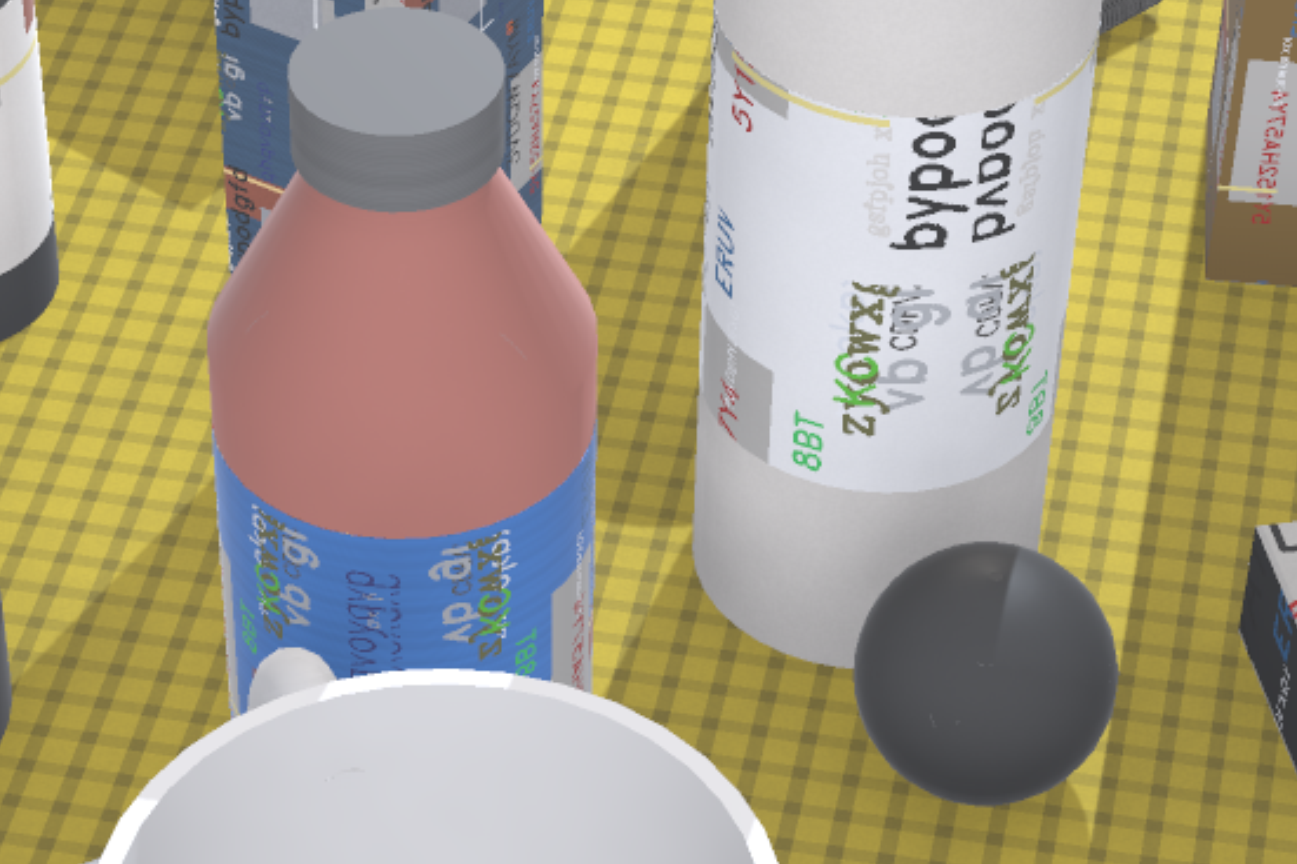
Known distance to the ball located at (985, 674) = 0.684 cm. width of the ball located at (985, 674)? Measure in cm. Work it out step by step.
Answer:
0.684 cm can't be right, so I'll go by the picture.
Distance from the camera ≈ 68.4 cm
Edge pixels: (855, 673), (1116, 673)
Size in pixels = 1116 − 855 = 261 px
Focal length ≈ 4290 px
Actual size = distance from the camera × size in pixels / focal length = 68.4 × 261 / 4290 = 4.2 cm
